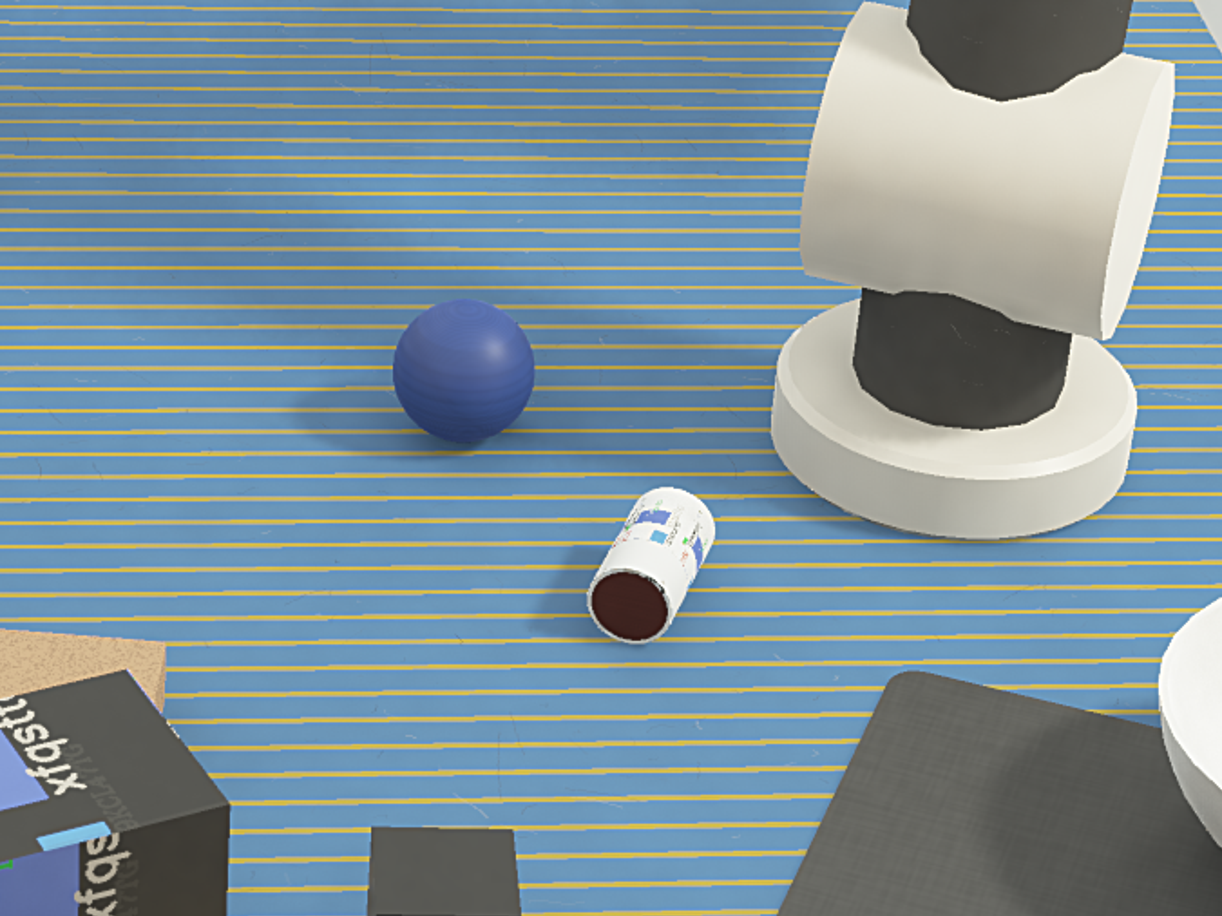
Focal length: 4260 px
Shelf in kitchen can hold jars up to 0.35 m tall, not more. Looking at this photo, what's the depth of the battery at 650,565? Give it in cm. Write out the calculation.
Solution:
True size ~ 3.2 cm
Opposite edges: (611, 544), (689, 585)
Size in the image = sqrt((689 - 611)**2 + (585 - 544)**2) = 88 px
Depth = focal length * true size / size in the image = 4260 * 3.2 / 88 = 154.9 cm
